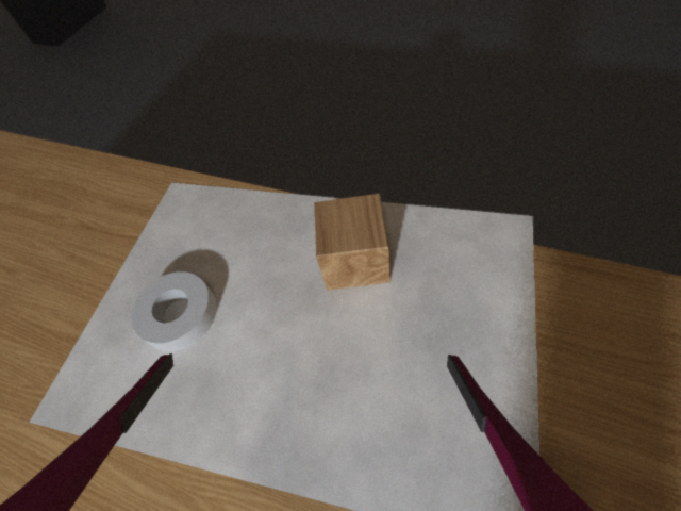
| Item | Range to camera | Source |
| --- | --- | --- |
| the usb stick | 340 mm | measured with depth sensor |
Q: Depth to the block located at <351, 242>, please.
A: 310 mm
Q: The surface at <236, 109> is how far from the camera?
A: 1900 mm
